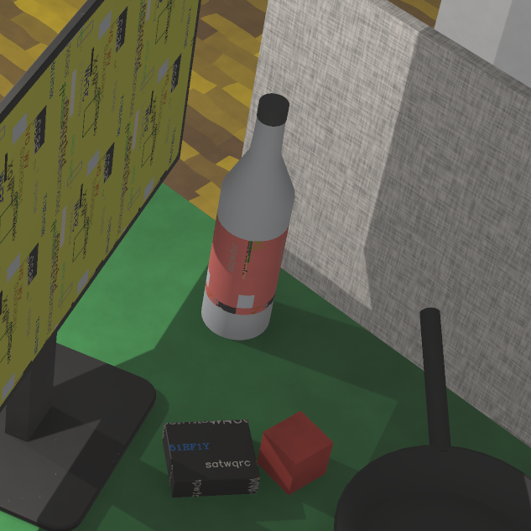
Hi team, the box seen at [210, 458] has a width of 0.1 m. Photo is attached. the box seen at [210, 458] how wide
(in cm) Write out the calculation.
Actual span ≈ 10.0 cm (given)
No estimate is needed, so the answer is 10.0 cm.
